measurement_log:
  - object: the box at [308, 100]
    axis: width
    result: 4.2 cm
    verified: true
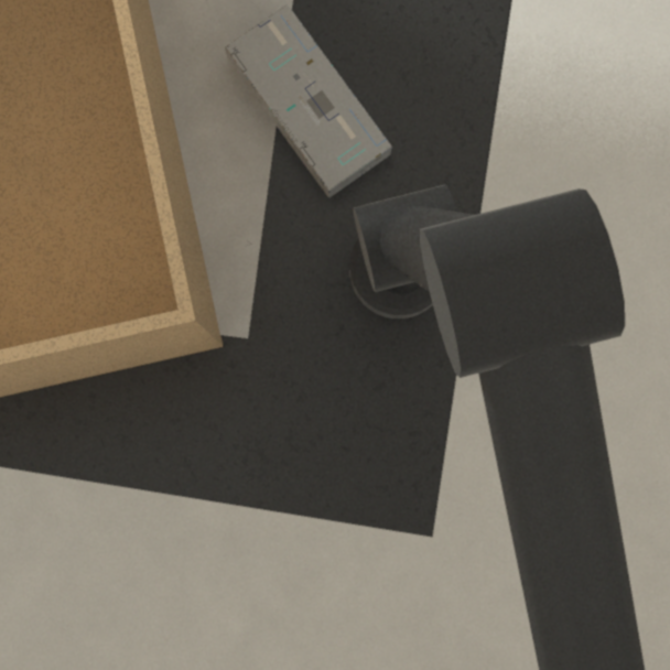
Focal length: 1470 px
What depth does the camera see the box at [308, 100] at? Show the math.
Physical size = 4.2 cm (as stated)
Opposite edges: (276, 123), (339, 77)
Apparent size = √((339 − 276)² + (123 − 77)²) = 78 px
Distance = focal length × physical size ÷ apparent size = 1470 × 4.2 ÷ 78 = 79.2 cm
